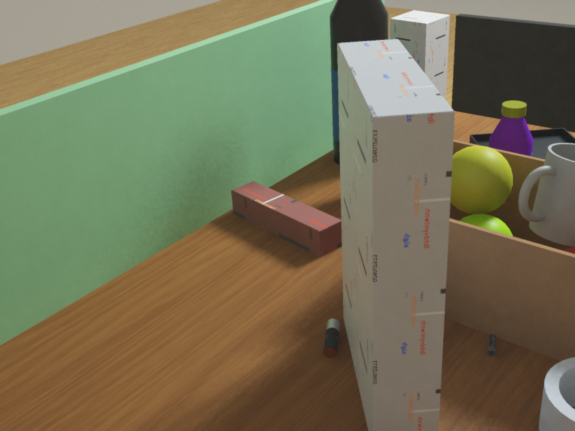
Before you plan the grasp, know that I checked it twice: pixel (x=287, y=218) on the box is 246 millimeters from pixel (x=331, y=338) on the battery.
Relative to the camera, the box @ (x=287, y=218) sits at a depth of 1012 millimeters.
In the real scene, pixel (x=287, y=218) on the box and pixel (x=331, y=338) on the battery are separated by 246 millimeters, point to point.
